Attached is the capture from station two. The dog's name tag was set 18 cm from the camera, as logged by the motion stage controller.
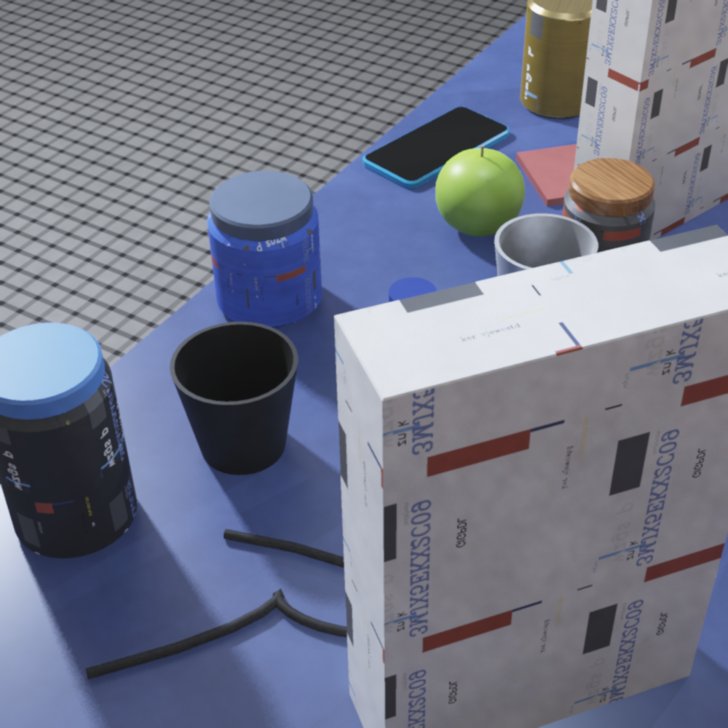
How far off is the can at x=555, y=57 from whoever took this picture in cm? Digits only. 115.6
